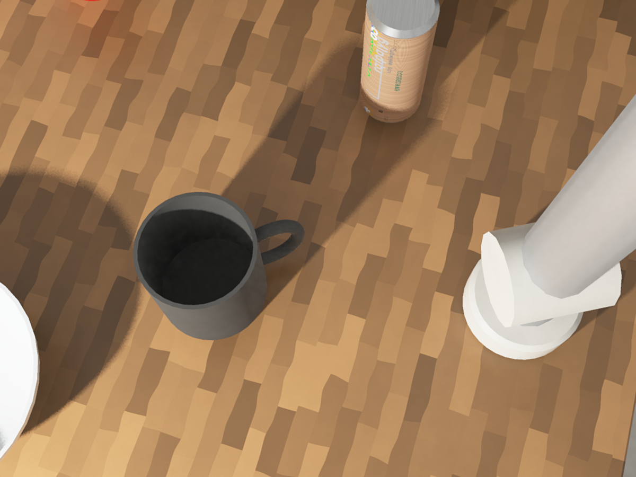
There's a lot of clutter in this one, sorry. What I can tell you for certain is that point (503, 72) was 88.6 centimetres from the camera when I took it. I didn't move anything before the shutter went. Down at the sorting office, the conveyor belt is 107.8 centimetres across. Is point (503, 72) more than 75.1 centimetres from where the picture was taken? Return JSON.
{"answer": true}

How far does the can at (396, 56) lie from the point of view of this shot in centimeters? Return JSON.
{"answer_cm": 74.1}

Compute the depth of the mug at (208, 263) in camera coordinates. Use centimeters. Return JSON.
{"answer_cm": 80.9}

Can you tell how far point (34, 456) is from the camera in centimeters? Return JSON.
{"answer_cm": 75.2}

